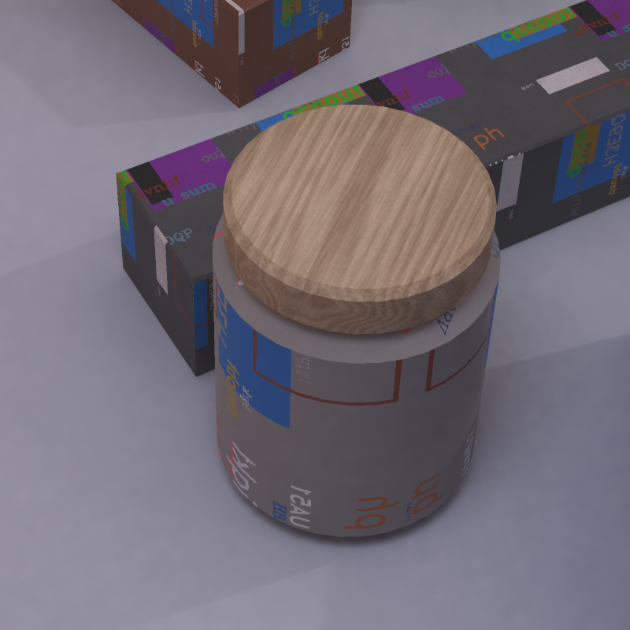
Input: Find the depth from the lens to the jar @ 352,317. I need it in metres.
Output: 0.417 meters.
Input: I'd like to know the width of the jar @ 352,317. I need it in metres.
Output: It's about 0.066 meters across.
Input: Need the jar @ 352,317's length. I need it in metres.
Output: I make the jar @ 352,317 about 0.109 meters.
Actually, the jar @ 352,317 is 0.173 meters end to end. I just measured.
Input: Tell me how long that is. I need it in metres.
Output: It's 0.173 meters, as stated.
